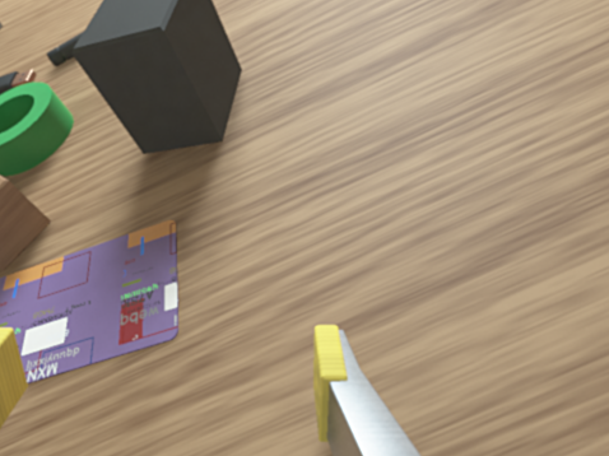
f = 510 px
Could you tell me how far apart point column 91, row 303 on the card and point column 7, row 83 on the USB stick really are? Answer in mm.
199
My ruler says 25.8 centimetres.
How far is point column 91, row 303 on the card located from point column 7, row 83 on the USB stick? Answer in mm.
258
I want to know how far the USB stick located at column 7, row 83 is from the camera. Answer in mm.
393
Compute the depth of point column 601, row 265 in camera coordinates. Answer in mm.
184
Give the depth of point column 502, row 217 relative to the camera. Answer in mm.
207
